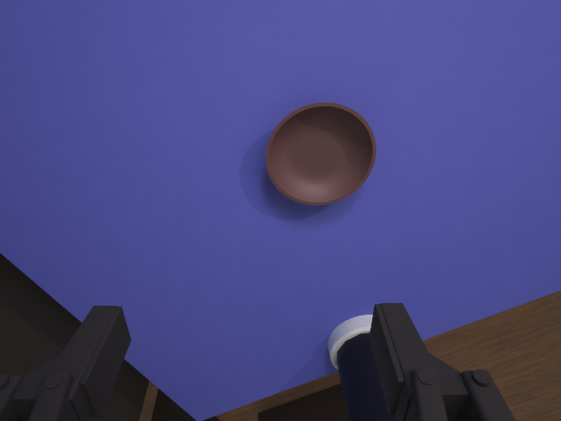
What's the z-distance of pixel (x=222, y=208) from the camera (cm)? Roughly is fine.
36 cm

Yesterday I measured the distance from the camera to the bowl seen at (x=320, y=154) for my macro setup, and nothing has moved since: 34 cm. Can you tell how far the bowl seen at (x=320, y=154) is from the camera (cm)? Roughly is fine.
34 cm

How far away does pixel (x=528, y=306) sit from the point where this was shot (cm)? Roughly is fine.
141 cm

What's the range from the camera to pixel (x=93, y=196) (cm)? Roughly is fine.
35 cm

